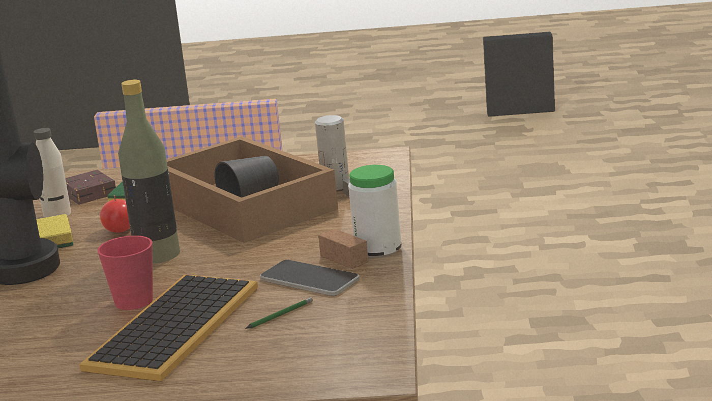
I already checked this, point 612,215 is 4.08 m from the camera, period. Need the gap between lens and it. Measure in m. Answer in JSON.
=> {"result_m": 4.08}
